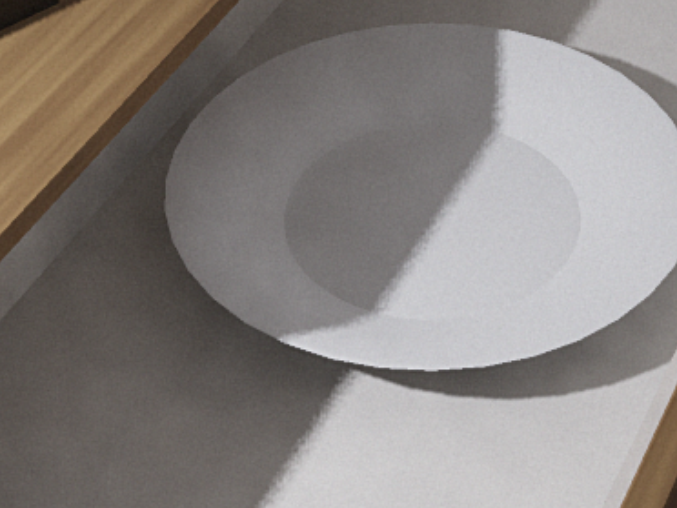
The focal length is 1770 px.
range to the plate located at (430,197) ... 69.8 centimeters
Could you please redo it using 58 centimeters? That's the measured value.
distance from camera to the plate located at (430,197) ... 58 centimeters
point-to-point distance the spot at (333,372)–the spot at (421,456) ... 4.2 centimeters
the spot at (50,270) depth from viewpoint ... 56.8 centimeters
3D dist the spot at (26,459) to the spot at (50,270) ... 7.8 centimeters
